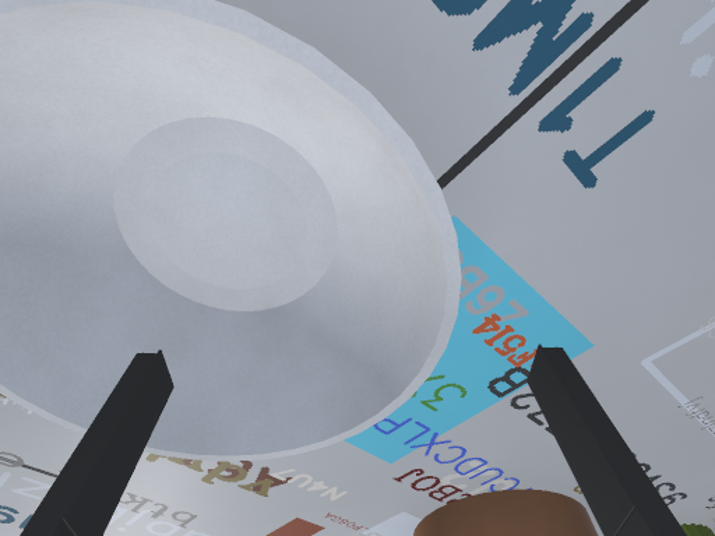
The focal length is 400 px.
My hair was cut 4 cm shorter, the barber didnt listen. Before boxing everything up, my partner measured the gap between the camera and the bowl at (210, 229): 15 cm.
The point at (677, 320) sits 19 cm from the camera.
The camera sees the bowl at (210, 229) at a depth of 15 cm.
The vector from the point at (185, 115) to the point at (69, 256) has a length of 7 cm.
